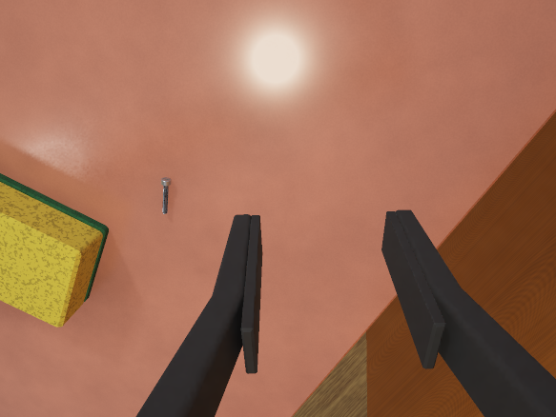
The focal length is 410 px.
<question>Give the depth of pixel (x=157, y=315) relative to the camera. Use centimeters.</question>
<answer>29.3</answer>
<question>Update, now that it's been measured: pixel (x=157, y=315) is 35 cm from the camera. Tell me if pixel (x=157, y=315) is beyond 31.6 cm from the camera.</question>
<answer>yes</answer>
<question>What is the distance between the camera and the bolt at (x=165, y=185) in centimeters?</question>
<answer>28.1</answer>
